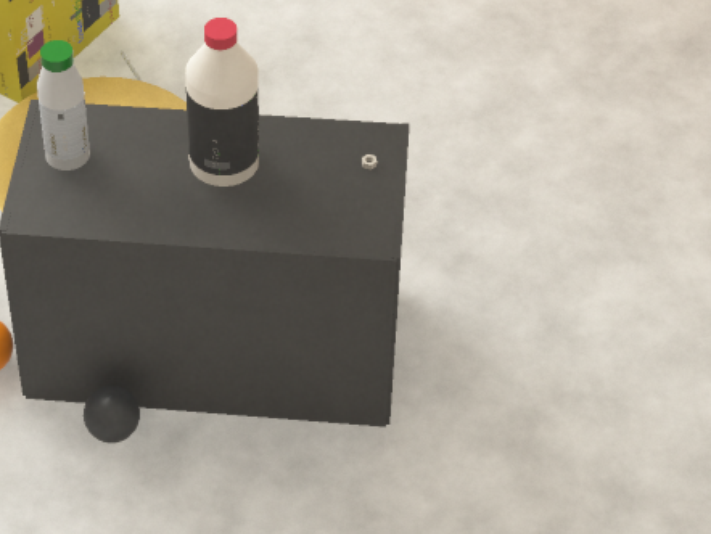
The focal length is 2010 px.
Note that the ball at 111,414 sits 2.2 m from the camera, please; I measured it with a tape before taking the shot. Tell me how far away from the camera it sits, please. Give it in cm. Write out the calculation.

Distance = 220.0 cm (your figure)
So the depth is 220.0 cm.
